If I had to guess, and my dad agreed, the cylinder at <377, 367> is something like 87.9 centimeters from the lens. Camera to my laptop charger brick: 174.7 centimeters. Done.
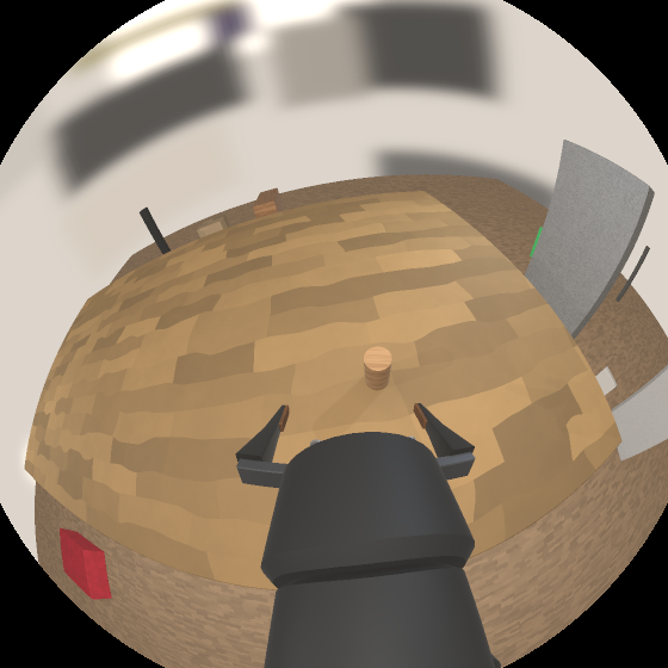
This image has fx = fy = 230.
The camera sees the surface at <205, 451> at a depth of 24 centimeters.
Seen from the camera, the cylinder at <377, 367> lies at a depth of 23.1 centimeters.
